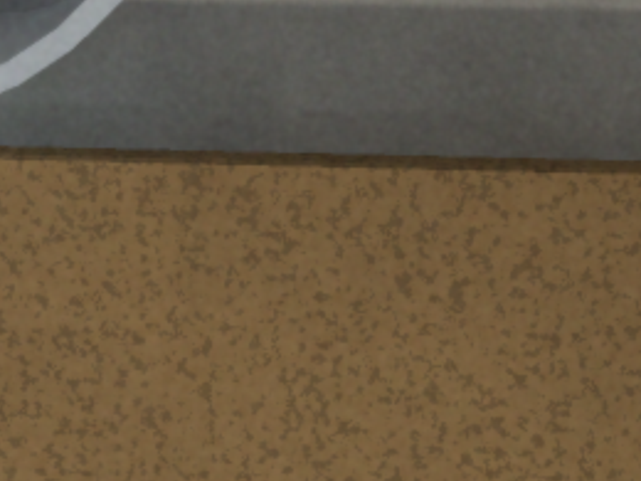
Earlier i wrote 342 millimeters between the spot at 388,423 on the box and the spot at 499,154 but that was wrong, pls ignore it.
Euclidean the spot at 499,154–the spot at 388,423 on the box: 54 millimeters
